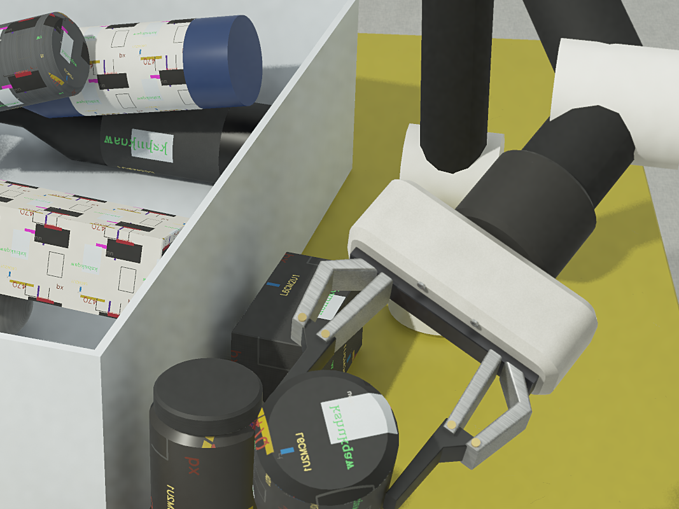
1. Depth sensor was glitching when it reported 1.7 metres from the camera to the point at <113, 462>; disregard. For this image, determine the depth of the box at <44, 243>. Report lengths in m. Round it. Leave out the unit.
1.31
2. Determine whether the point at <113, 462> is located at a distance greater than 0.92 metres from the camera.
yes
